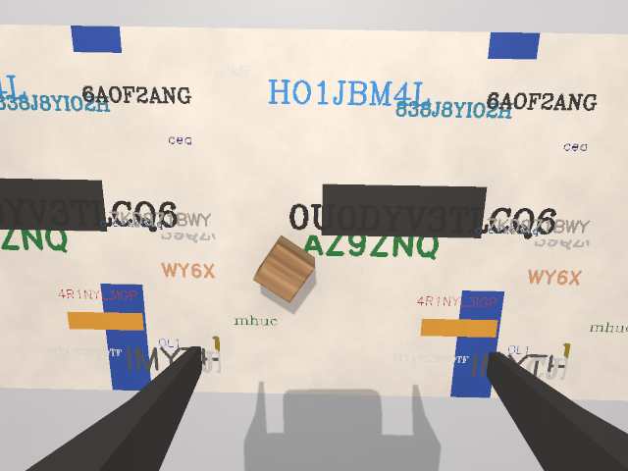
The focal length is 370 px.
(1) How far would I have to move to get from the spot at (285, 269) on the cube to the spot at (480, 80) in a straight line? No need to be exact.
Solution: 16 centimetres
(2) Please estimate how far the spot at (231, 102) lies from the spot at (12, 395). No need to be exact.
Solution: 26 centimetres
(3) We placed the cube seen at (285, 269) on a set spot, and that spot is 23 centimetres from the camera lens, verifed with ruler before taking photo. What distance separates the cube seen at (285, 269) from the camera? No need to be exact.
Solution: 23 centimetres
